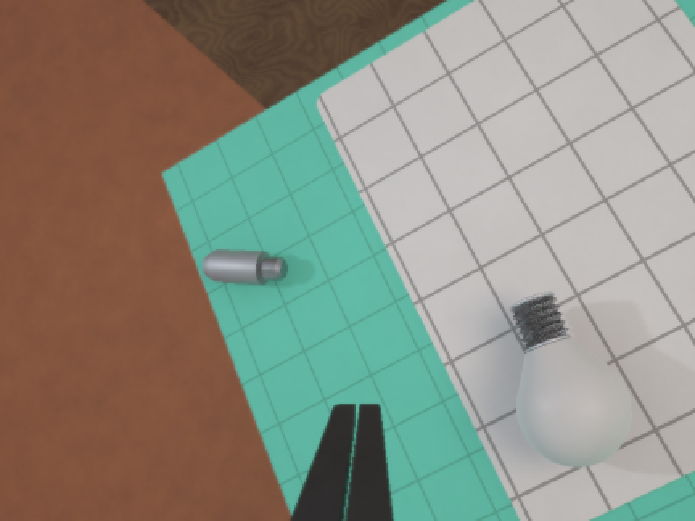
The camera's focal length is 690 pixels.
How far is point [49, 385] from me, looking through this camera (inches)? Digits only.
61.8

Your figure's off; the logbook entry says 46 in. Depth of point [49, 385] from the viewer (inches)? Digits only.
46

